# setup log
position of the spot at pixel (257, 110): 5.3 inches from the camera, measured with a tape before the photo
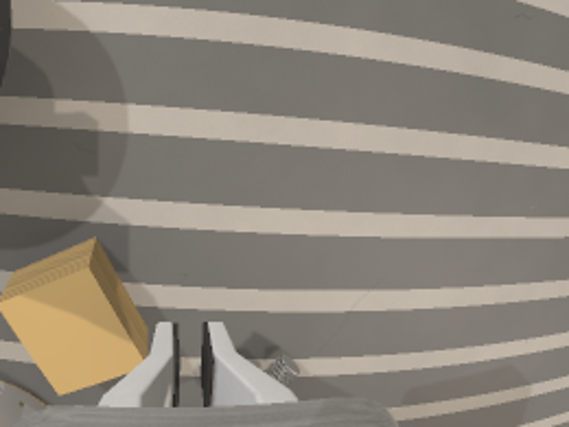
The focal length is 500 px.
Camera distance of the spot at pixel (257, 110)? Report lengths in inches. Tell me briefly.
Using the given value, 5.3 inches.
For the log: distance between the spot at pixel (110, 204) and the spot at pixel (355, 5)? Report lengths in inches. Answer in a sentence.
I get 3.5 inches.
